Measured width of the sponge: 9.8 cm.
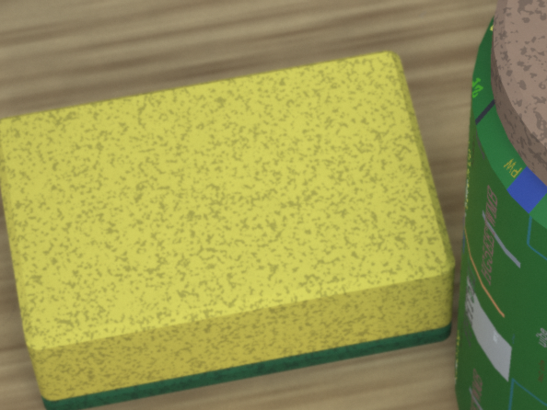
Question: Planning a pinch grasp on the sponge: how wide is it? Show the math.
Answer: Physical size = 9.8 cm (from the question)
No estimate is needed, so the answer is 9.8 cm.
